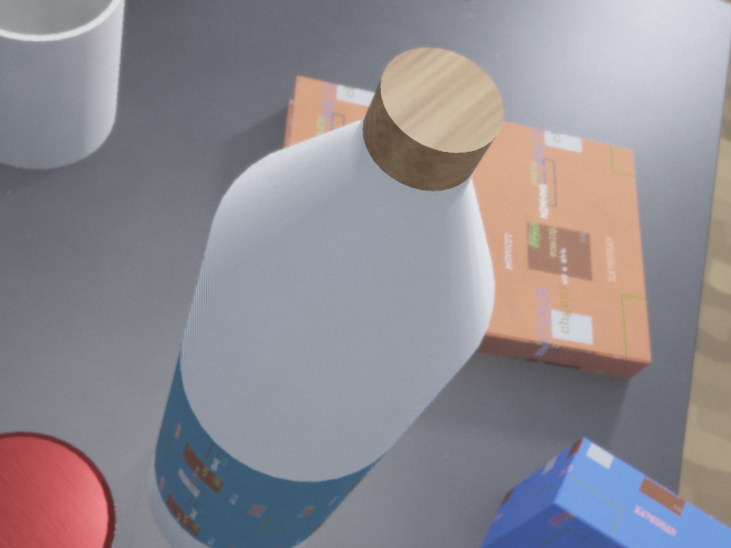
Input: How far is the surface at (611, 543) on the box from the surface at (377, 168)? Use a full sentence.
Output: In the real scene, the surface at (611, 543) on the box and the surface at (377, 168) are separated by 26.6 centimetres, point to point.
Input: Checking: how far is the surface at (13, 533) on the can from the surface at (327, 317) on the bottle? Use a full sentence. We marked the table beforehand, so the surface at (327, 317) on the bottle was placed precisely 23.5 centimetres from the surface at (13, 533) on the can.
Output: Measured in 3D, the distance from the surface at (13, 533) on the can to the surface at (327, 317) on the bottle is 23.5 centimetres.
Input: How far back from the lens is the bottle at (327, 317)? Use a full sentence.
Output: Measured from the camera, the bottle at (327, 317) is 26.3 centimetres away.
